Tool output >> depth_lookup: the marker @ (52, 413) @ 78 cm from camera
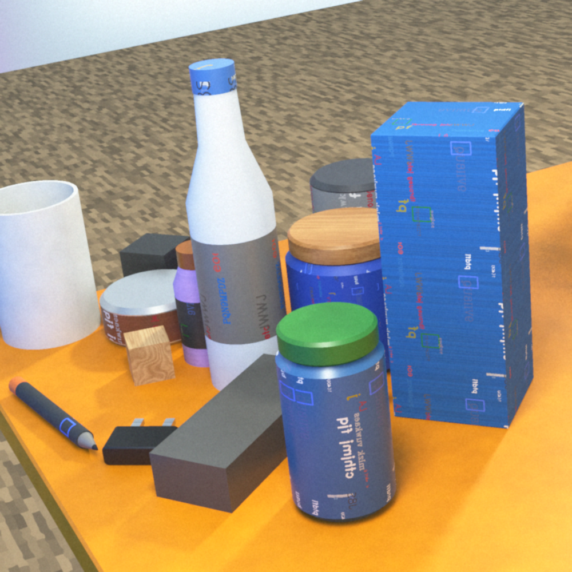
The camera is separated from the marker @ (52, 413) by 78 cm.
